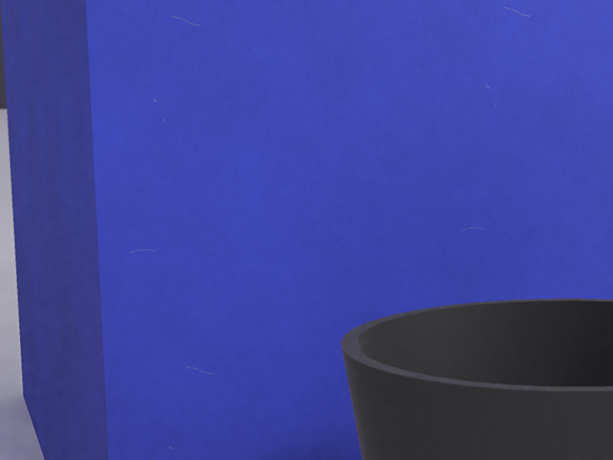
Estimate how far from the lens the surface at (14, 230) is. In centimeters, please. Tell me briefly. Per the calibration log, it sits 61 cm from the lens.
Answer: The camera is 61 cm from the surface at (14, 230).
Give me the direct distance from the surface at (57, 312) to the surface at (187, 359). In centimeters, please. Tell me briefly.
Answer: I get 11 cm.
